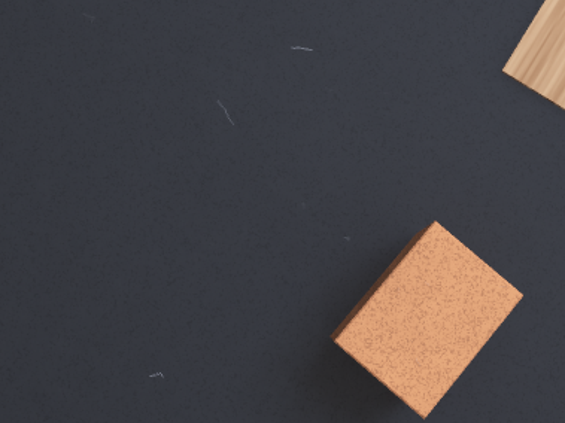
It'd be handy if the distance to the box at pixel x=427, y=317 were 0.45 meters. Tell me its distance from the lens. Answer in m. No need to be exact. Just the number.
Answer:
0.3
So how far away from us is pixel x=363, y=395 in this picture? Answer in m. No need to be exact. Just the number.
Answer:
0.36
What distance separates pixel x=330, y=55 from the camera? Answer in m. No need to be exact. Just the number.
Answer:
0.38
